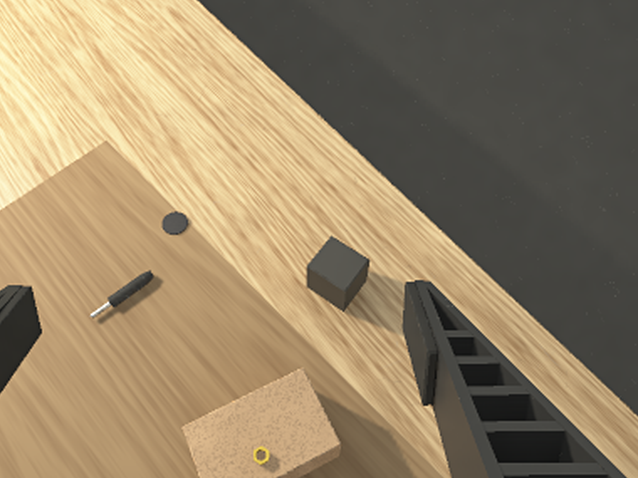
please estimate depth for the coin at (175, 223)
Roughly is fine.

Approx. 52 cm.

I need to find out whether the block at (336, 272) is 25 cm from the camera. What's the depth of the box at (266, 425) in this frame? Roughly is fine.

Approx. 39 cm.

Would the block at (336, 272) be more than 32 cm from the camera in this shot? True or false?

True.

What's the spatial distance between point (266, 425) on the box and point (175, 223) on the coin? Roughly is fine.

Approx. 21 cm.

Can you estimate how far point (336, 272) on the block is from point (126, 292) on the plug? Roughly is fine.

Approx. 17 cm.

